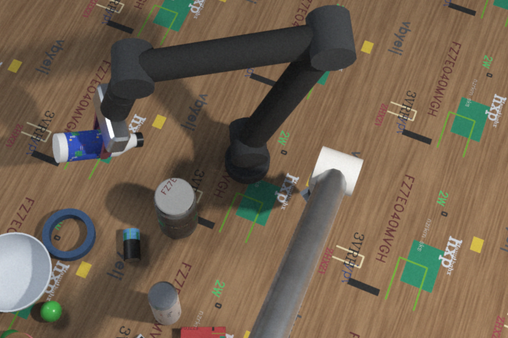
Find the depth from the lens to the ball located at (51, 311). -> 1.53 meters.
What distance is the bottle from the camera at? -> 1.52 meters.
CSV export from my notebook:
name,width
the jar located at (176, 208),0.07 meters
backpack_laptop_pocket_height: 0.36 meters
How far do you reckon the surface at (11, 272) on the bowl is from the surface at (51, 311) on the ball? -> 0.12 meters.
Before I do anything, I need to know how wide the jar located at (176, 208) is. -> 0.07 meters.
